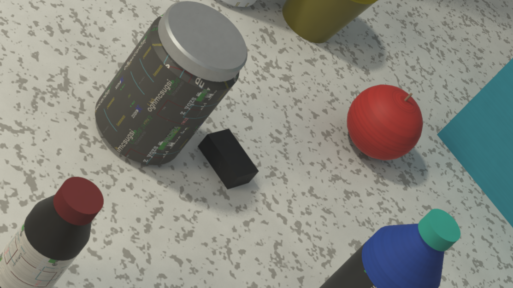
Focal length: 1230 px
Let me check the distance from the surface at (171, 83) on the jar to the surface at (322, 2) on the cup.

31.7 centimetres.

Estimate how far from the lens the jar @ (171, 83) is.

95 centimetres.

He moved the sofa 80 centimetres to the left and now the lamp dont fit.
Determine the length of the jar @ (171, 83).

14 centimetres.

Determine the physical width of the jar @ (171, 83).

7.9 centimetres.

